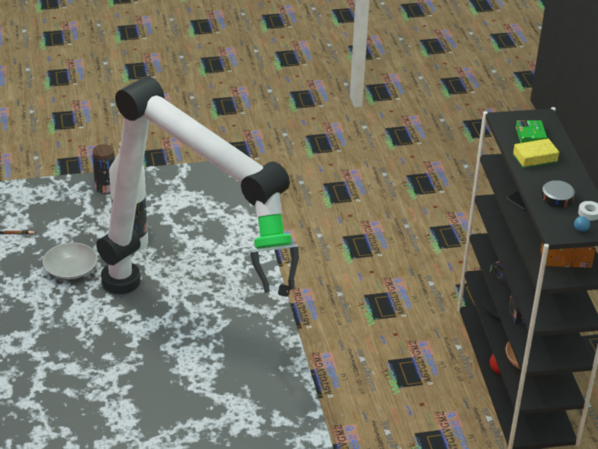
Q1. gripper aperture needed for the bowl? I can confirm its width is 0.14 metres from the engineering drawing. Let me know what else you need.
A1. 0.14 metres

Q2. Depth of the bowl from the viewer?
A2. around 3.6 metres

